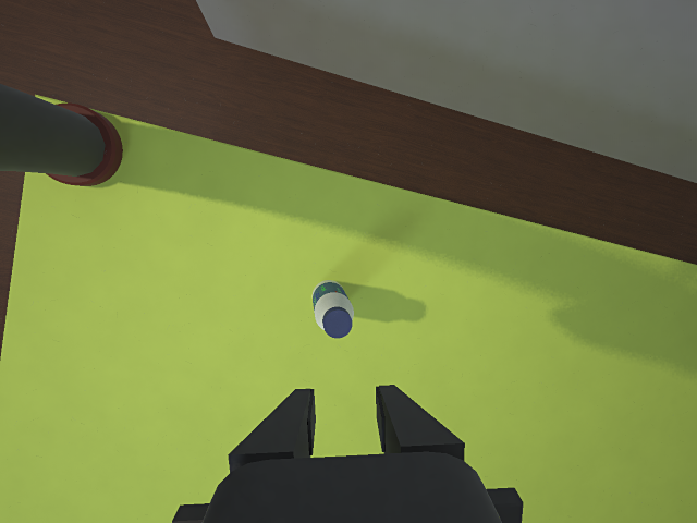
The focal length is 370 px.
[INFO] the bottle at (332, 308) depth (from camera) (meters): 0.378
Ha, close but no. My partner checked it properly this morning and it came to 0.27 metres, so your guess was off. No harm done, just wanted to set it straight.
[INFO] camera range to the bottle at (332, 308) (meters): 0.27
